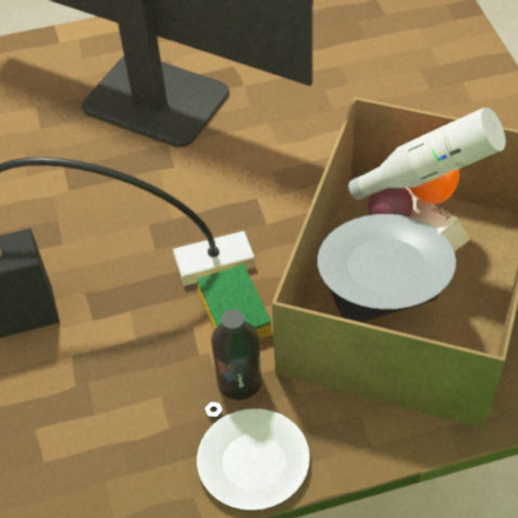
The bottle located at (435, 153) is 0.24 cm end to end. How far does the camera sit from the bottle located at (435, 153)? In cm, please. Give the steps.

0.24 cm can't be right, so I'll go by the picture.
Physical size: about 23.6 cm
Endpoints: (350, 192), (500, 125)
Size in the image = sqrt((500 - 350)^2 + (192 - 125)^2) = 164 px
Focal length: about 970 px
Distance from the camera = focal length * physical size / size in the image = 970 * 23.6 / 164 = 139.6 cm
